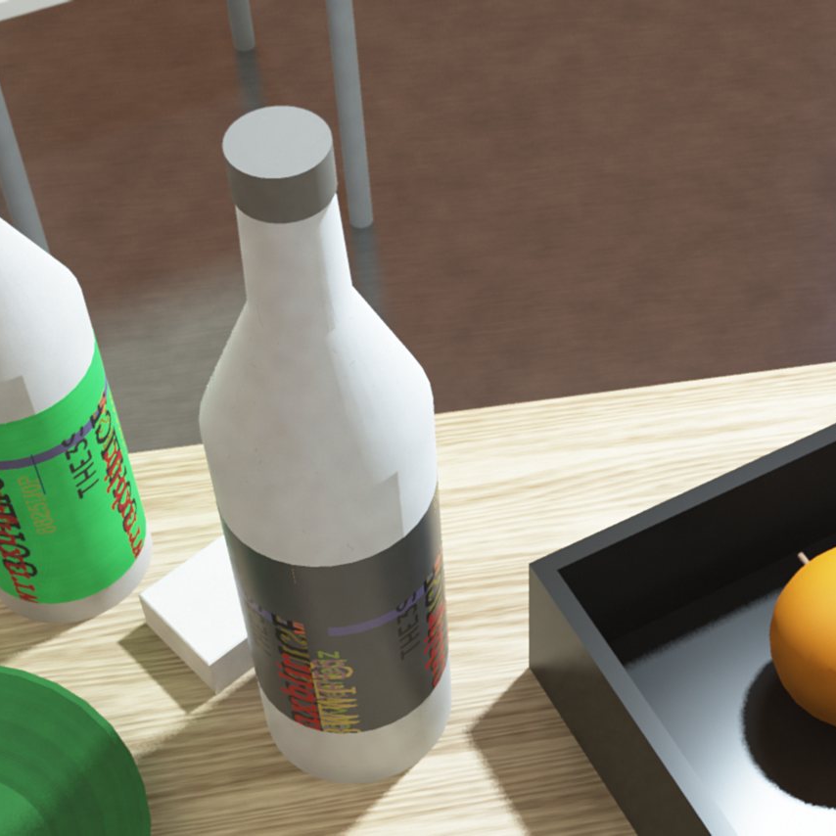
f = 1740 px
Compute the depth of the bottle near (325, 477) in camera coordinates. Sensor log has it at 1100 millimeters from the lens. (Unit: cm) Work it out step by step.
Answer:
Distance = 110.0 cm (your figure)
There's nothing to calculate: the depth is 110.0 cm.
